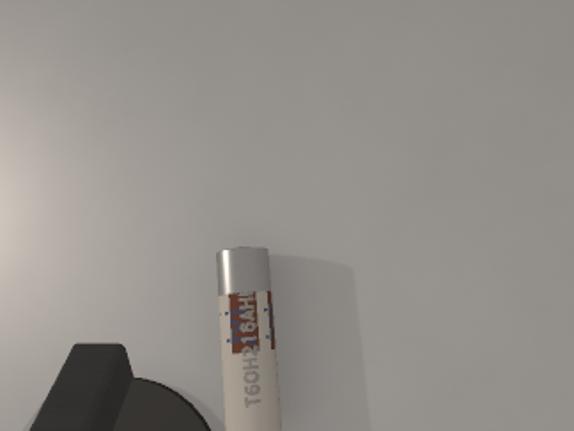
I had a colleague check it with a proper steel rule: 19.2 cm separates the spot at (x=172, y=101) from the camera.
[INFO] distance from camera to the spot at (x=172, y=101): 19.2 cm
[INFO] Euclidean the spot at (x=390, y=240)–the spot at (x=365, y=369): 3.9 cm
